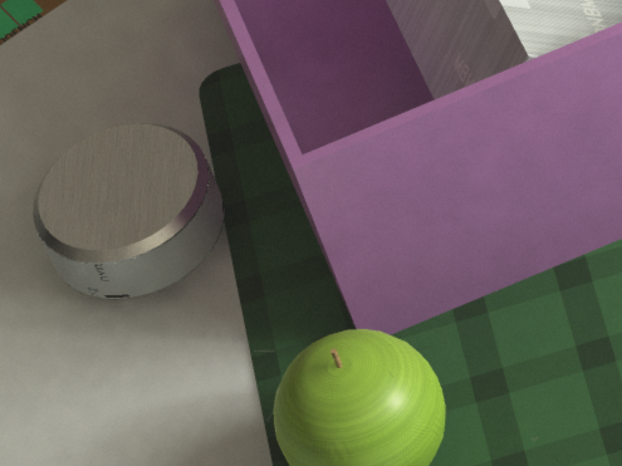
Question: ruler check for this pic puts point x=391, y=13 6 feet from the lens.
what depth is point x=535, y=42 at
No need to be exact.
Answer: roughly 5 feet

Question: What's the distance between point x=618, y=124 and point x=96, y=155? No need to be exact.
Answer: roughly 1 foot

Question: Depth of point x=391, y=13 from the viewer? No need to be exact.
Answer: 6 feet

